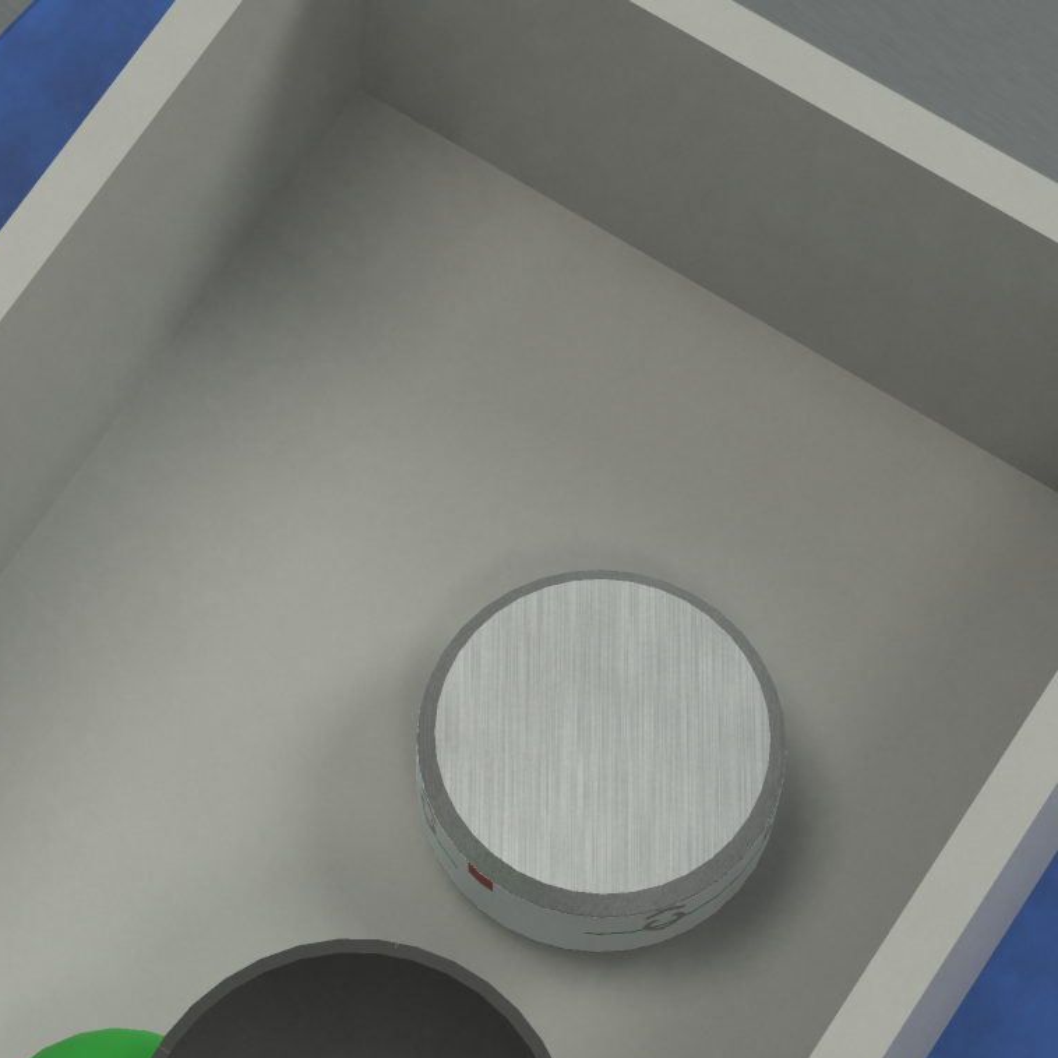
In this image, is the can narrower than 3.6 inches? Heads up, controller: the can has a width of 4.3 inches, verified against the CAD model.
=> no
